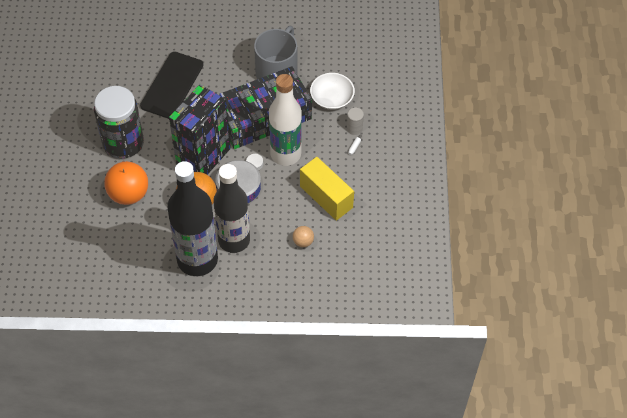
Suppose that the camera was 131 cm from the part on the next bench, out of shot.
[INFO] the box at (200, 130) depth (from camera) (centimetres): 220
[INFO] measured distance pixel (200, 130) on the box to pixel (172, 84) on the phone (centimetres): 27
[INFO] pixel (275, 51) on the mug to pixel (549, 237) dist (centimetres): 114
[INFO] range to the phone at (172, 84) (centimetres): 244
